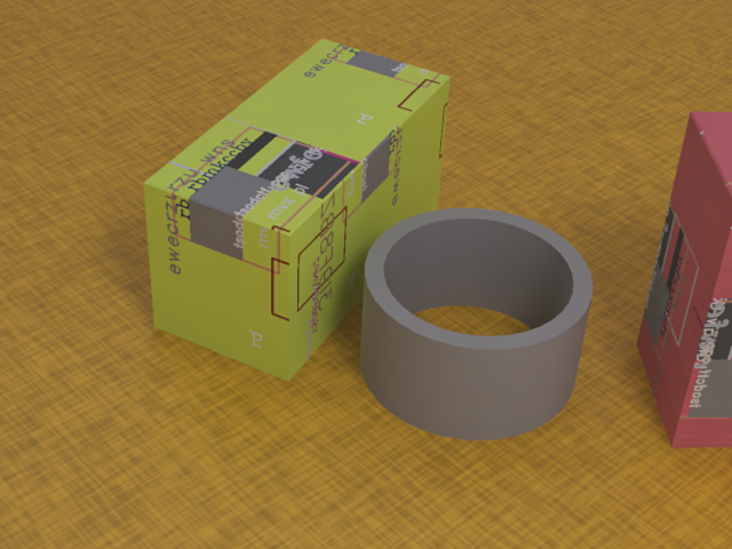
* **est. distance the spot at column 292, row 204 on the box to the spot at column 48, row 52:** 30.2 centimetres
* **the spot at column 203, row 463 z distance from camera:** 49.2 centimetres
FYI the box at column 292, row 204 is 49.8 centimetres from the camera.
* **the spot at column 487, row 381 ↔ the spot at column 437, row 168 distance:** 15 centimetres
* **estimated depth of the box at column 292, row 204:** 49.8 centimetres
